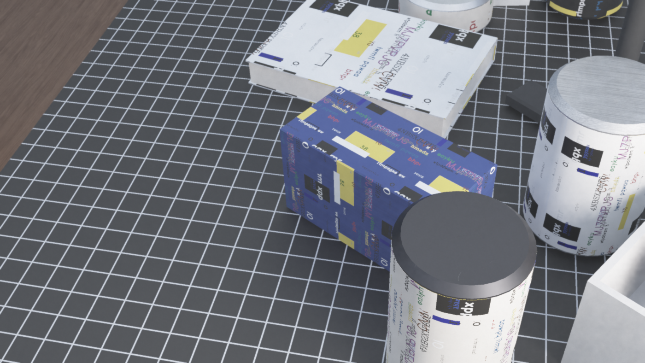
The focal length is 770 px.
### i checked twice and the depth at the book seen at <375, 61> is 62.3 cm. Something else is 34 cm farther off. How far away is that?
96.3 cm

